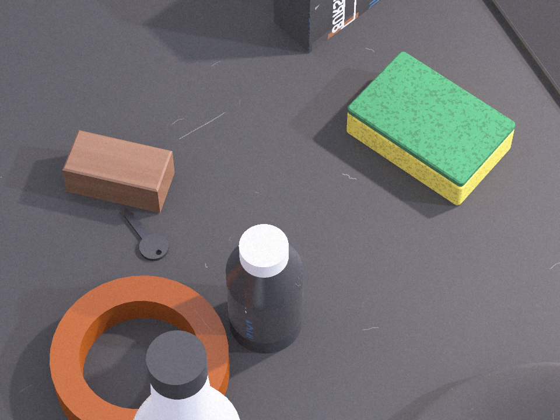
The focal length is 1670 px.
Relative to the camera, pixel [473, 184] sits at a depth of 113.7 cm.
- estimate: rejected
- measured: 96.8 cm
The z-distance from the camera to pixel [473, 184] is 96.8 cm.
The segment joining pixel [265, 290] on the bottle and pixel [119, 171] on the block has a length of 13.6 cm.
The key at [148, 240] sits 95.8 cm from the camera.
